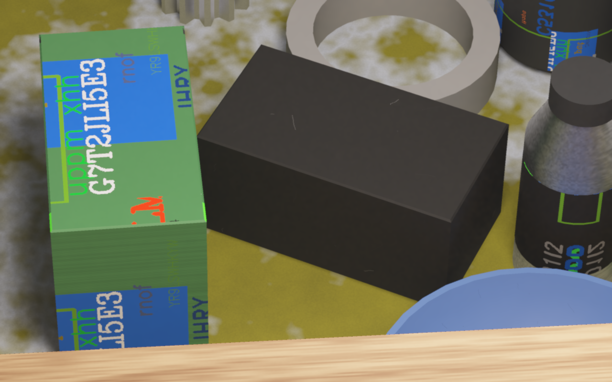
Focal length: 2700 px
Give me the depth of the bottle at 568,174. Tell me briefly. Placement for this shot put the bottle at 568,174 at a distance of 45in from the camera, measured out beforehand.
Using the given value, 45in.
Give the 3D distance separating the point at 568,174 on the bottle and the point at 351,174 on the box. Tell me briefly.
Straight line: 4in.
